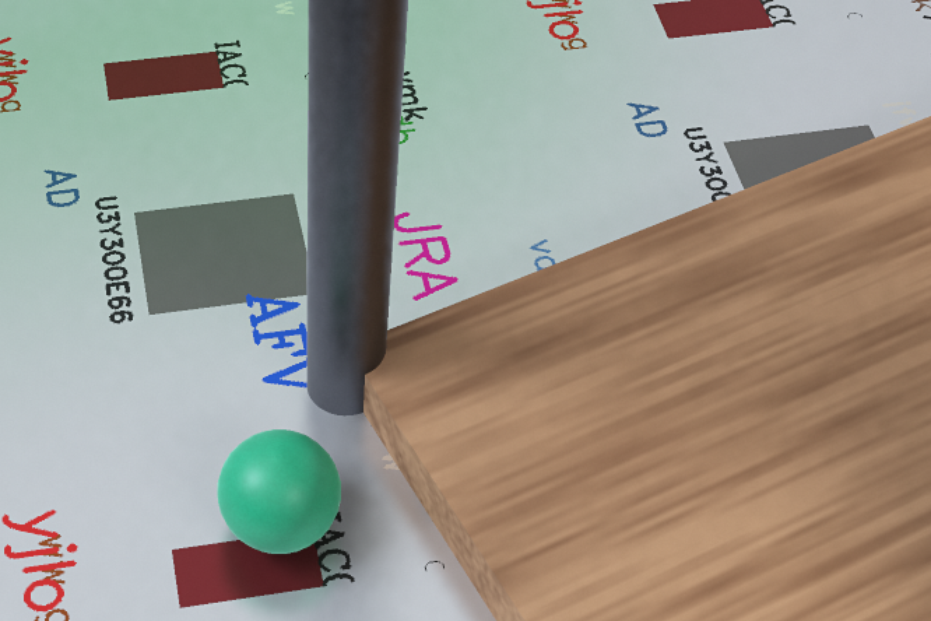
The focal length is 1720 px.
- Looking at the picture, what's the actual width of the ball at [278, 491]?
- 1.1 in
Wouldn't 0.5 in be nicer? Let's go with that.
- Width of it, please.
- 1.1 in
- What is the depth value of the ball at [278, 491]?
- 15.6 in
